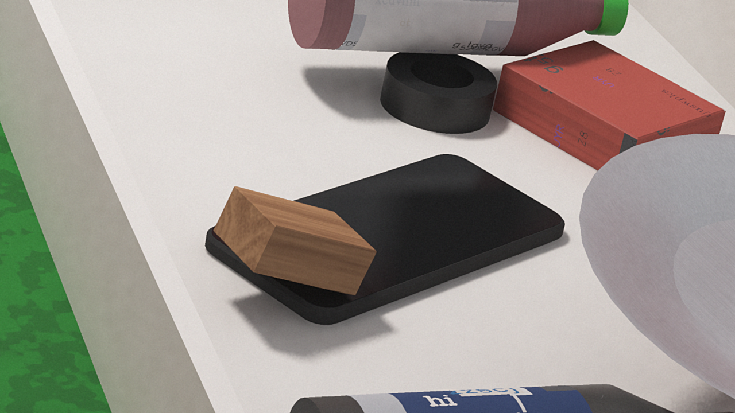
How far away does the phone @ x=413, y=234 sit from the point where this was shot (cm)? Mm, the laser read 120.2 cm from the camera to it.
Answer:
120.2 cm
